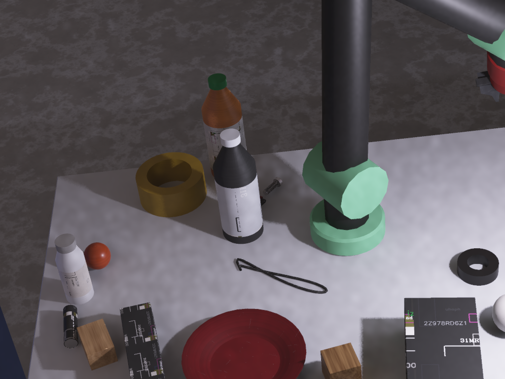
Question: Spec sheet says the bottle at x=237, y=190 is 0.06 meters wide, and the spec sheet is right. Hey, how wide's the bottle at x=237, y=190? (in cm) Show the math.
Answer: True size = 6.0 cm (your figure)
There's nothing to calculate: the width is 6.0 cm.
